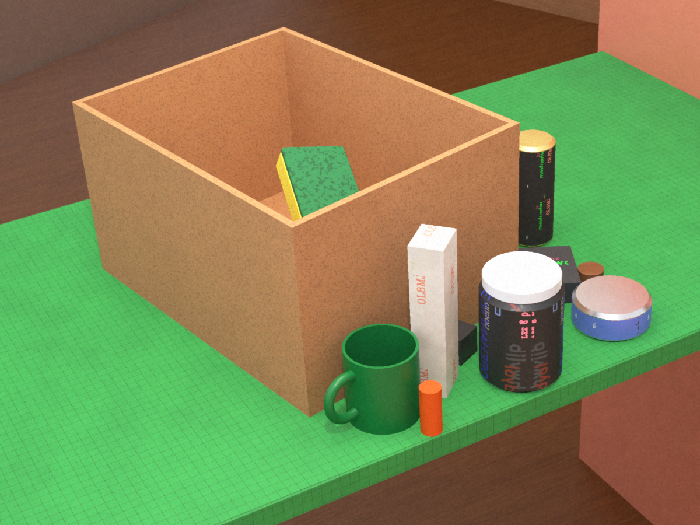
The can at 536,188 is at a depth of 5 ft.
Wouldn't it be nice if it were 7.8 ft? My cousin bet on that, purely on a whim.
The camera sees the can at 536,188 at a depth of 5 ft.
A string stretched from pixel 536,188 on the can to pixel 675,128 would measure 1.3 ft.
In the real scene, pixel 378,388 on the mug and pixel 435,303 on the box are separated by 0.3 ft, point to point.
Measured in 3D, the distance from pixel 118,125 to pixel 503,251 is 1.4 ft.
